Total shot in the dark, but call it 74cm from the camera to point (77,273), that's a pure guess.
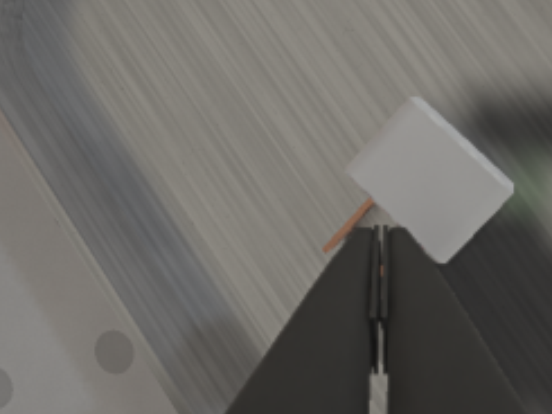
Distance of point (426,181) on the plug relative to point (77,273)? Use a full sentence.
The segment joining point (426,181) on the plug and point (77,273) has a length of 10.7cm.
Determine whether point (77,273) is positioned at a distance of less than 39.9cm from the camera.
Yes
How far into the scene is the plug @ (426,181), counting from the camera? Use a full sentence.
The camera depth at the plug @ (426,181) is 13cm.
